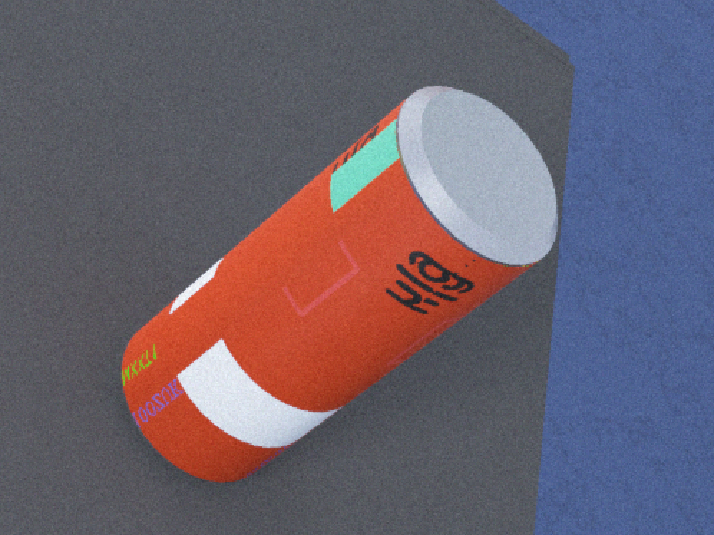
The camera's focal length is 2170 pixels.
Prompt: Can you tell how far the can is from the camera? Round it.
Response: 0.55 metres

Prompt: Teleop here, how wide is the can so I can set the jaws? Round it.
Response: 0.05 metres

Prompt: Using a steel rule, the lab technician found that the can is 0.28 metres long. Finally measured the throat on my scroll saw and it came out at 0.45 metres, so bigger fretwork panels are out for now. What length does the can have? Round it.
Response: 0.28 metres

